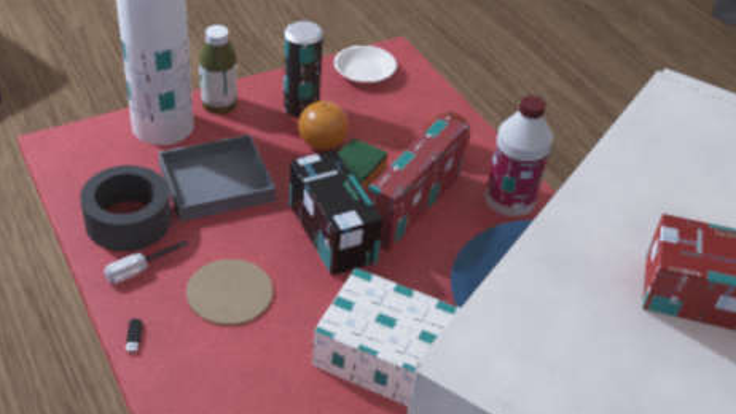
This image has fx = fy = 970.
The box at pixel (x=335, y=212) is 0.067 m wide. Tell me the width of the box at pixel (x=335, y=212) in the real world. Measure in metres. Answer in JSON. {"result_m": 0.067}
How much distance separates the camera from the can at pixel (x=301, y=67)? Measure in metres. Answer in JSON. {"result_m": 1.013}
